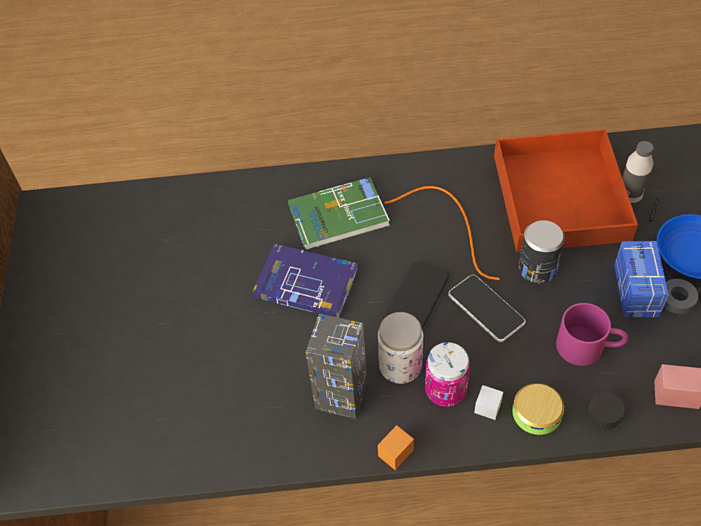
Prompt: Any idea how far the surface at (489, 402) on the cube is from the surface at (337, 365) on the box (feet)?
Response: About 1 ft.

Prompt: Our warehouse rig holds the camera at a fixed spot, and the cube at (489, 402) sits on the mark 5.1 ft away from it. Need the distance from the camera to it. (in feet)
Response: 5.1 ft.

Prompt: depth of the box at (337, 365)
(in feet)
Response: About 4.7 ft.

